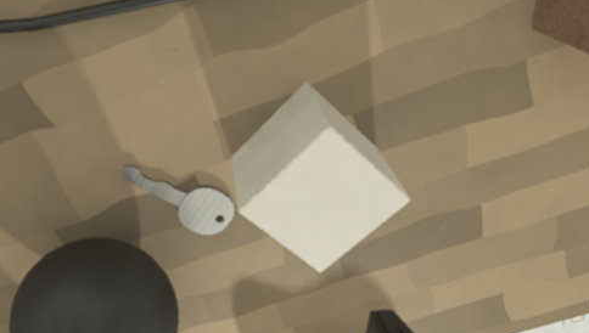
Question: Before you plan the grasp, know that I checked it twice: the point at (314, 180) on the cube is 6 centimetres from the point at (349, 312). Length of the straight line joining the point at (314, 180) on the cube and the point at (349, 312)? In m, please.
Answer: 0.06

